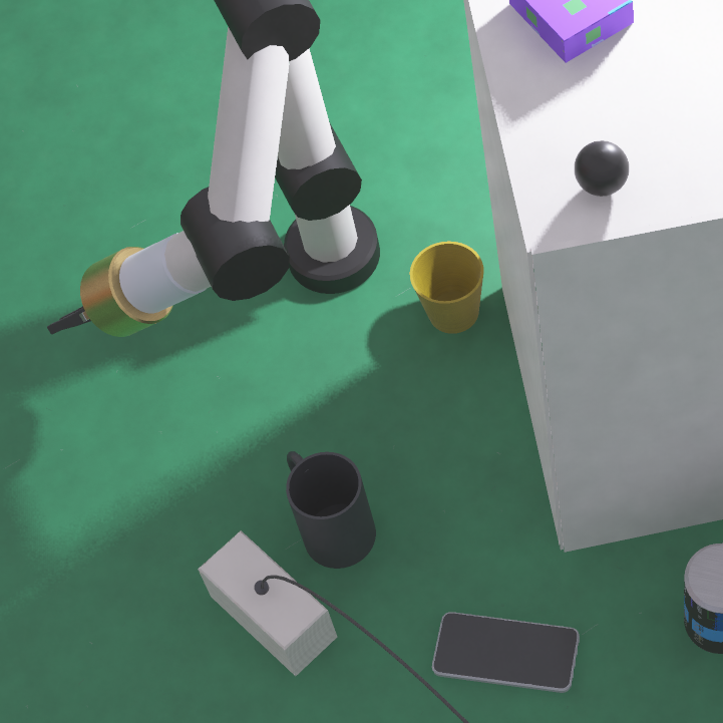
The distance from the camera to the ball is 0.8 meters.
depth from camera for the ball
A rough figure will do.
Depth: 0.8 meters.
